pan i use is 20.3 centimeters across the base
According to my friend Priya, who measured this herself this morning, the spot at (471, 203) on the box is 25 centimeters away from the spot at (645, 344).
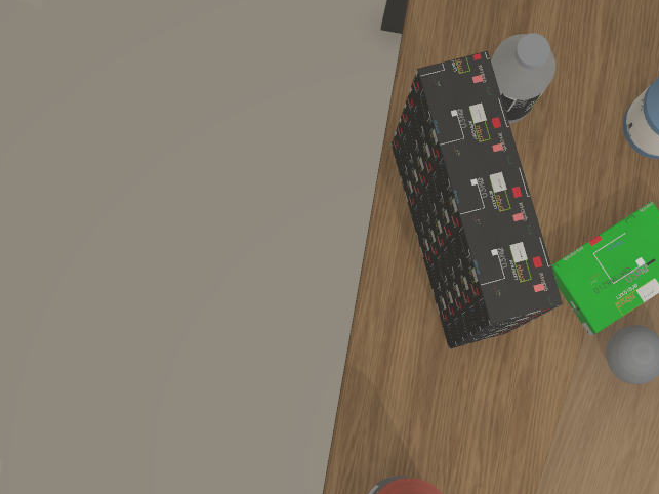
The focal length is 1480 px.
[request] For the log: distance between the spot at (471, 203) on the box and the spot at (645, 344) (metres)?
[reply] 0.25 metres
